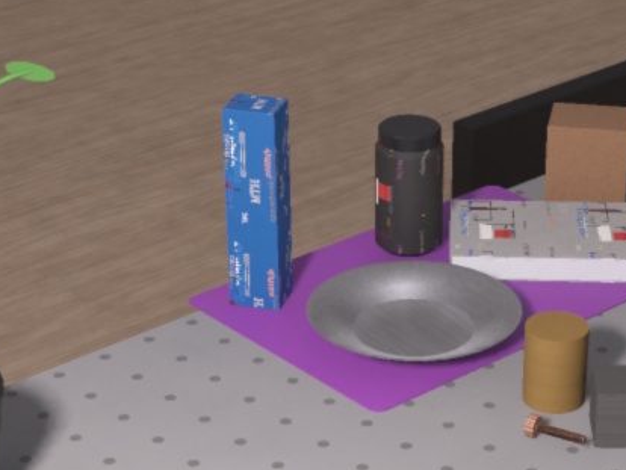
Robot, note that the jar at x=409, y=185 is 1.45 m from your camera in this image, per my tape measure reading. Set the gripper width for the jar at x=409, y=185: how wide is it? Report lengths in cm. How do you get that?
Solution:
Depth = 145.0 cm (your figure)
Endpoints: (375, 185), (442, 185)
Span in pixels = 442 − 375 = 67 px
Focal length ≈ 1850 px
Physical span = depth × span in pixels / focal length = 145.0 × 67 / 1850 = 5.3 cm
